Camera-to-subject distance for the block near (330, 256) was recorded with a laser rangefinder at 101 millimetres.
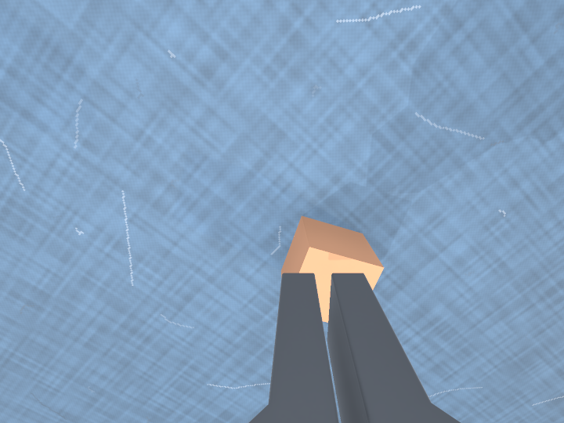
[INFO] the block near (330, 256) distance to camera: 101 millimetres
